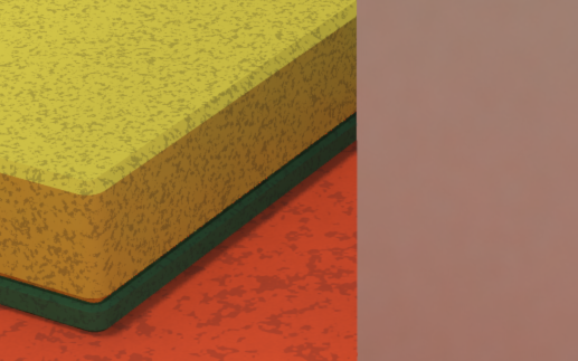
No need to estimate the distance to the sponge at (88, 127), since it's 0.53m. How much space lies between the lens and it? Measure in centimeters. 53 cm
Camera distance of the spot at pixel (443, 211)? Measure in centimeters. around 47.8 cm
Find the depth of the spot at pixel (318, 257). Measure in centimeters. around 54.9 cm
